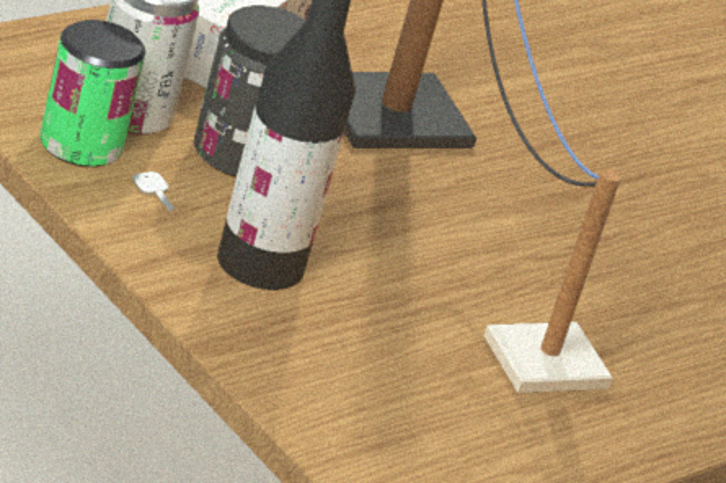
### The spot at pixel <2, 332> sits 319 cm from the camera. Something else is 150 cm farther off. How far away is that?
469 cm

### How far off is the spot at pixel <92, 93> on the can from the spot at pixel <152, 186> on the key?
10 cm

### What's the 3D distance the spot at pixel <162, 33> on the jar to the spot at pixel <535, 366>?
44 cm

